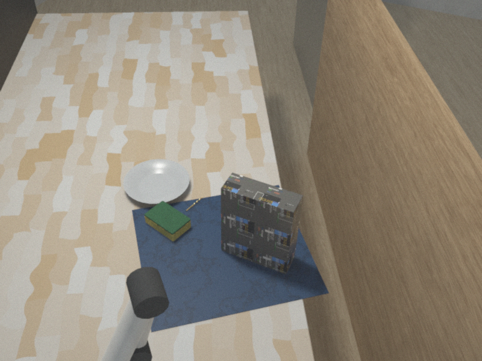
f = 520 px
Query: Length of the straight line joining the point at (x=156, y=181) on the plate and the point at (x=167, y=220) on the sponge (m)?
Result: 0.186 metres
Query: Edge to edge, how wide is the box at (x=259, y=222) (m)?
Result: 0.183 metres
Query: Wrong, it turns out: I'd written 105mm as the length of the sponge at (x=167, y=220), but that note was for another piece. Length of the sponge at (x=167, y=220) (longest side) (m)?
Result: 0.109 metres
